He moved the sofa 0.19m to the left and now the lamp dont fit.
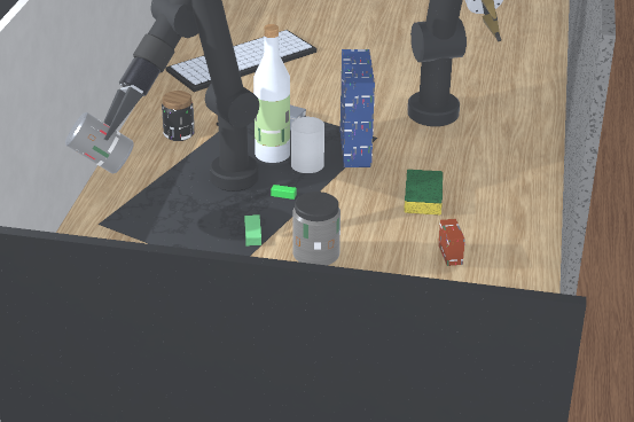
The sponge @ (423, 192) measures 0.07m across.
